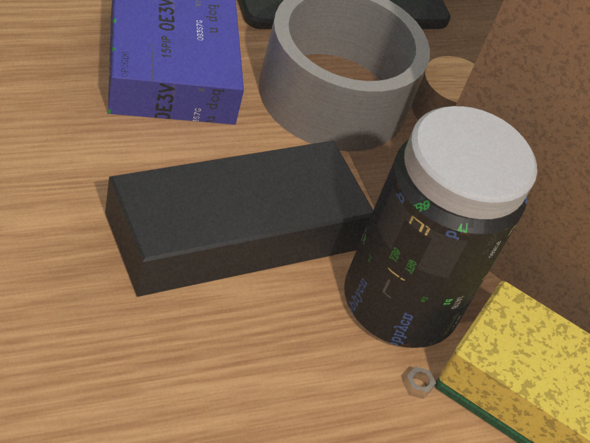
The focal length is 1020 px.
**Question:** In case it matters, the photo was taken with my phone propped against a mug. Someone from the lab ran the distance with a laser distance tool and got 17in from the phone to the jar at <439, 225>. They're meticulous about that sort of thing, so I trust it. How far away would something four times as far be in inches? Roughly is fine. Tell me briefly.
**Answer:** That comes to 68in.

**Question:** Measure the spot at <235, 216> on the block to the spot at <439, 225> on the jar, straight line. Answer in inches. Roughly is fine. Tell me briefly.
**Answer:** Straight line: 4in.

